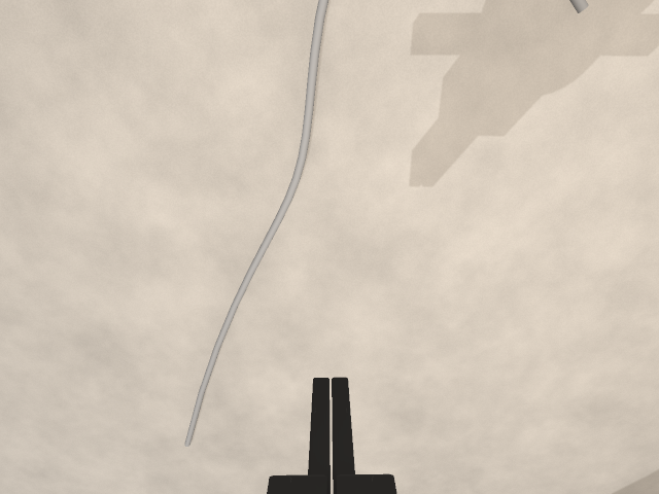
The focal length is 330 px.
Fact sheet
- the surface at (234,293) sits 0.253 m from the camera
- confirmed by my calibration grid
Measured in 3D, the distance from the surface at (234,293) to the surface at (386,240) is 0.121 m.
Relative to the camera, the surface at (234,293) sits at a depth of 0.253 m.
